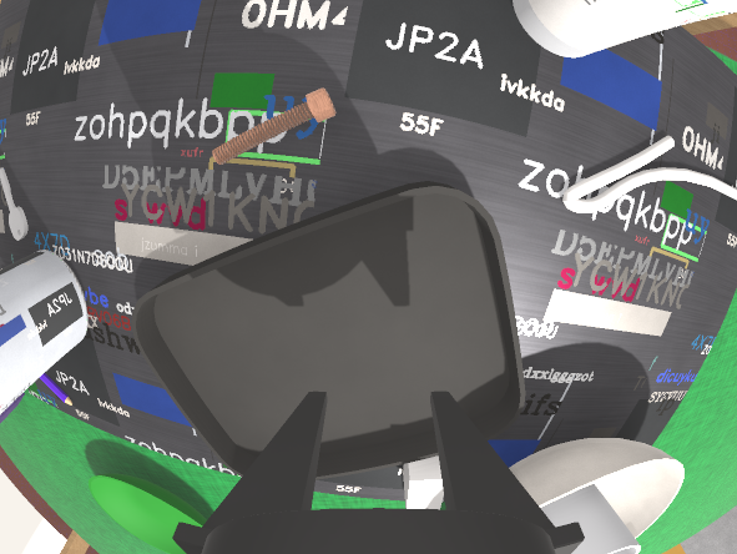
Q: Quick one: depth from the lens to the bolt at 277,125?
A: The bolt at 277,125 sits about 4.7 inches away.
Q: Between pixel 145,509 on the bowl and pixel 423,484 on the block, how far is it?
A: Estimated: 11.9 inches.
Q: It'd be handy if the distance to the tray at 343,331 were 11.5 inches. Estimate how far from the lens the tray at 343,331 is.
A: Roughly 6.3 inches from the viewpoint.
